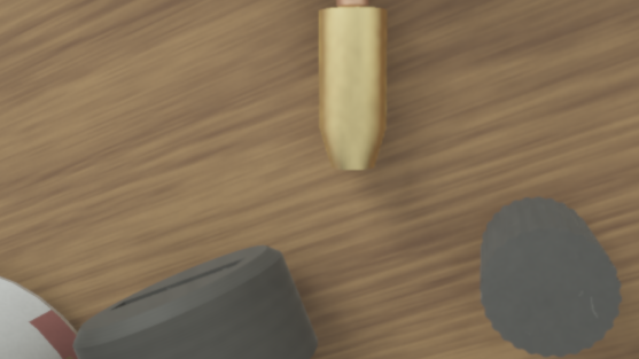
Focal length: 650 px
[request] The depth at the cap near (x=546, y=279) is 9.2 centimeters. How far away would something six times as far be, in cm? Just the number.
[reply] 55.2
